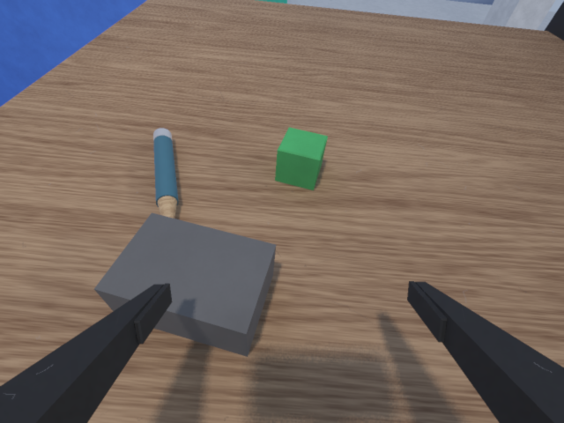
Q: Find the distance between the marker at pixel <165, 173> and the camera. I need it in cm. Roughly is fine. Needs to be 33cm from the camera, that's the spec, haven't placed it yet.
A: Somewhere near 22cm.
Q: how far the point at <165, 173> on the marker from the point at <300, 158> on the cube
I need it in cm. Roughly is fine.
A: About 10cm, straight-line.
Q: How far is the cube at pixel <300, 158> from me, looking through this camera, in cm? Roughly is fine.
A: The cube at pixel <300, 158> sits about 22cm away.
